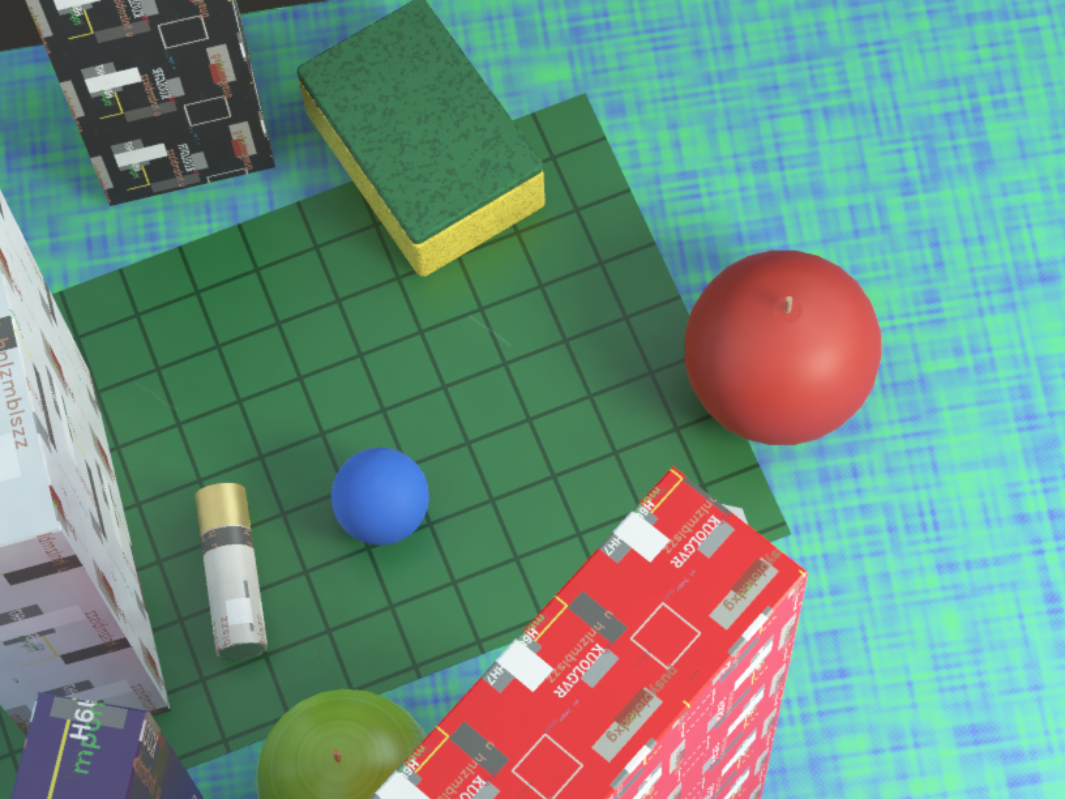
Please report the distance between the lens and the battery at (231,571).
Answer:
roughly 1044 millimeters
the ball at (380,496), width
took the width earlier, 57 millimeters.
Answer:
57 millimeters
